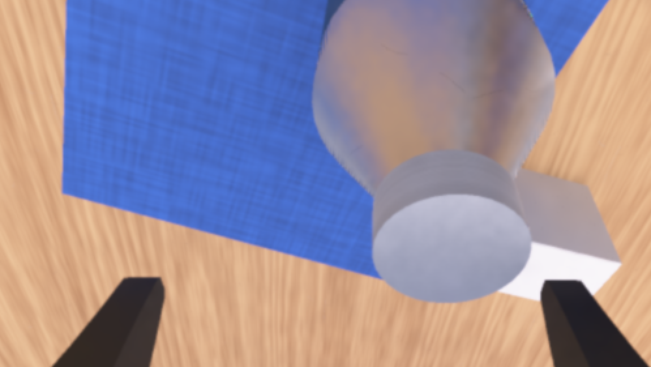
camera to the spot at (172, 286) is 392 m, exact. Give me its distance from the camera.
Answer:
That 392 m doesn't fit this picture. I'd estimate 392 millimetres.
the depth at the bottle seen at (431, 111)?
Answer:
It's 113 millimetres away.
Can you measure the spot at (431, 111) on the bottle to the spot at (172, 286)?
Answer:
It's about 318 millimetres.
